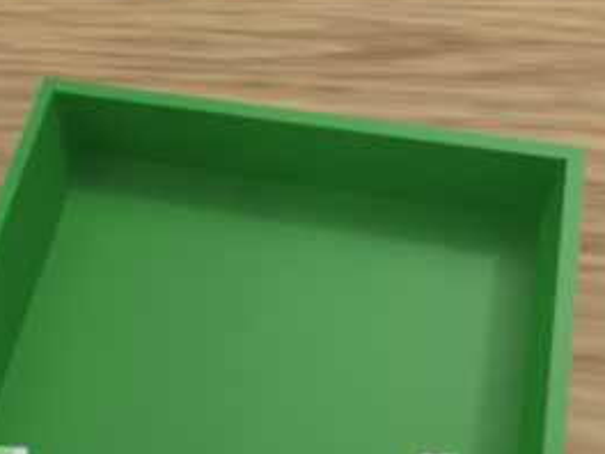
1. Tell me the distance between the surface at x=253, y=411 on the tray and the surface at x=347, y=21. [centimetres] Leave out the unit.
11.7
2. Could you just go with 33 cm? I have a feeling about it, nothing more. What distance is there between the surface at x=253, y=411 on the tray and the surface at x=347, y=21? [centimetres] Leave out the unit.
11.7
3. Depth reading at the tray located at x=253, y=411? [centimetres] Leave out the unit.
20.4
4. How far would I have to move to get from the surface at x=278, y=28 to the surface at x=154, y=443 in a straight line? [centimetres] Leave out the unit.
12.4
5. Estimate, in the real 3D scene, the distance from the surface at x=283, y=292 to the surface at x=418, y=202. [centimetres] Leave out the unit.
4.1
